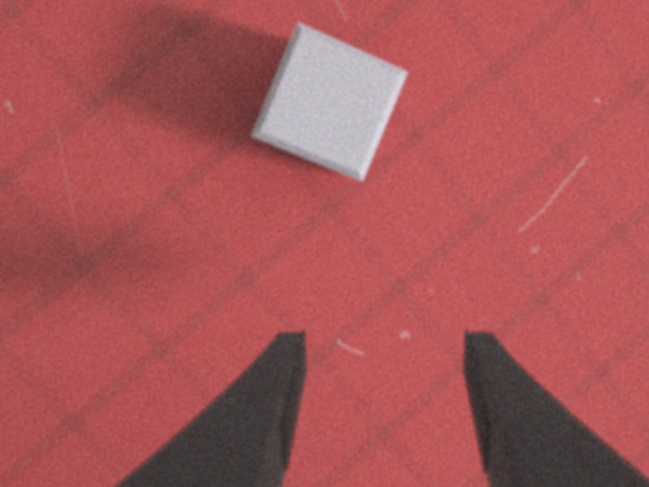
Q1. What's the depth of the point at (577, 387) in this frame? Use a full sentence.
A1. In camera coordinates, the point at (577, 387) has a depth of 0.166 meters.

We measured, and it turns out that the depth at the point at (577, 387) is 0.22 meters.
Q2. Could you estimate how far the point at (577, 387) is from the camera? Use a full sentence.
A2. Relative to the camera, the point at (577, 387) sits at a depth of 0.22 meters.

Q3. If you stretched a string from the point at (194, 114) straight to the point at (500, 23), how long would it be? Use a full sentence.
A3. Going straight from the point at (194, 114) to the point at (500, 23) covers 0.095 meters.

